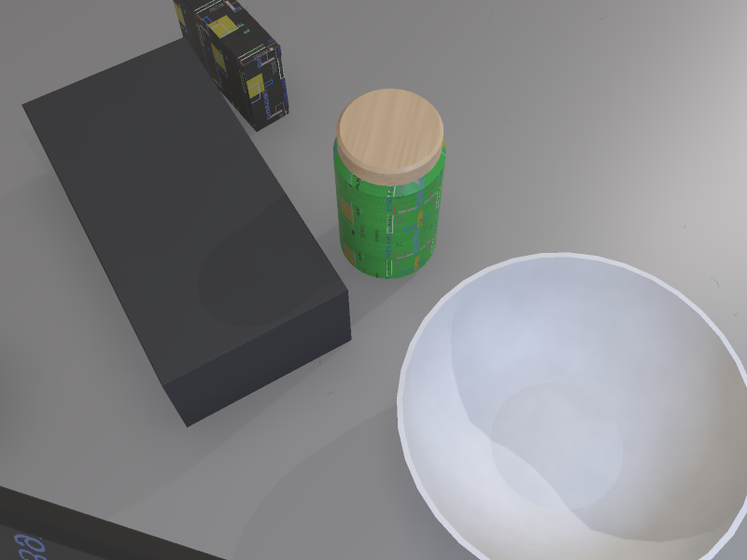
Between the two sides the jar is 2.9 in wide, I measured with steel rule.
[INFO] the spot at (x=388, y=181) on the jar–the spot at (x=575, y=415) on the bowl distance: 8.7 in
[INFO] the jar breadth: 2.9 in
